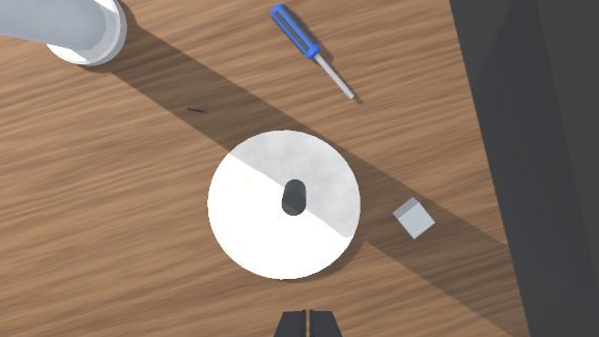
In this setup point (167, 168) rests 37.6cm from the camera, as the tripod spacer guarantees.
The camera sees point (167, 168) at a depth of 37.6cm.
